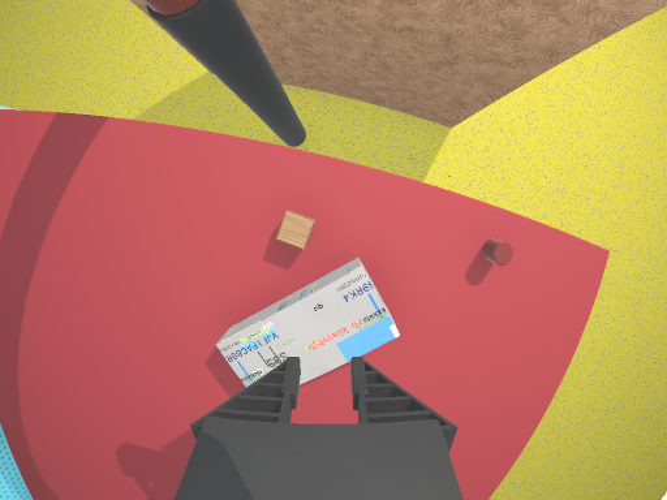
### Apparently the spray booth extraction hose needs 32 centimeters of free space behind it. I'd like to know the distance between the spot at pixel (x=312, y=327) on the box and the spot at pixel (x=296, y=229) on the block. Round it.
8 centimeters

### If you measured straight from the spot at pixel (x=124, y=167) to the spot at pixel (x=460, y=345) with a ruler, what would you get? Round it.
41 centimeters

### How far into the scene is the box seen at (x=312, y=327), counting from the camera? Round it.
27 centimeters

